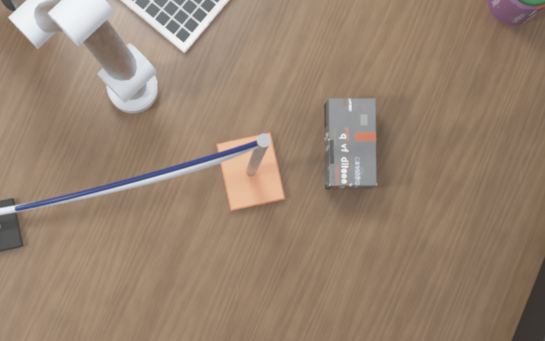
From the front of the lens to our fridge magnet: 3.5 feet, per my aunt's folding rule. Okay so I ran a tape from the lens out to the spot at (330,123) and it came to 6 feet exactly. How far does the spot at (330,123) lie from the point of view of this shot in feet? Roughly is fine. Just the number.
6
